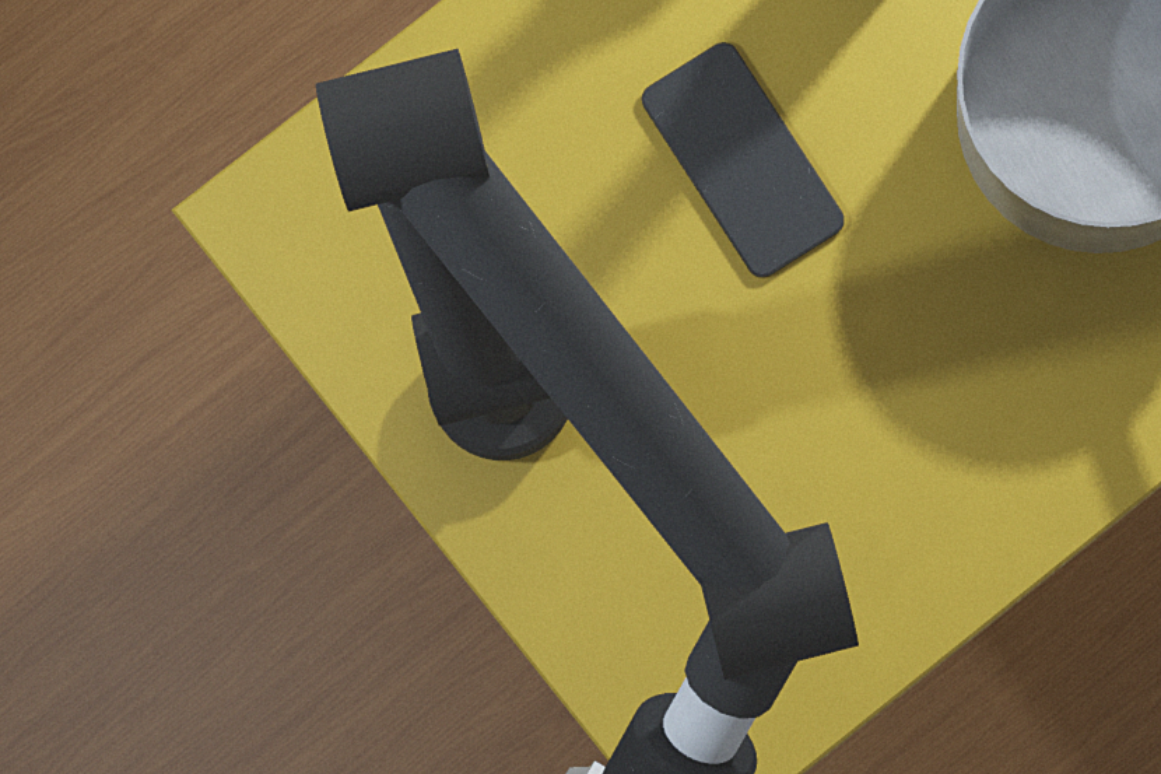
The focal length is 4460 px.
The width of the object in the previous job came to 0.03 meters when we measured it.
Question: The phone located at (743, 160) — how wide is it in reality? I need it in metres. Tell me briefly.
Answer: Probably around 0.07 meters.

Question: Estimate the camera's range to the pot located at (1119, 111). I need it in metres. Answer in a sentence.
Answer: The depth is 3.04 meters.

